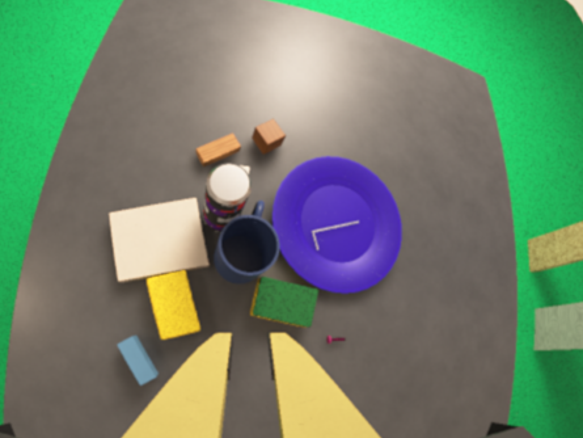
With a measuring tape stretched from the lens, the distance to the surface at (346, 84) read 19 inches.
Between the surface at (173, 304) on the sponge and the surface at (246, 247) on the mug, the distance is 4 inches.
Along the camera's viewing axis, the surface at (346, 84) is 19 inches out.
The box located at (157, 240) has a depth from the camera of 13.3 inches.
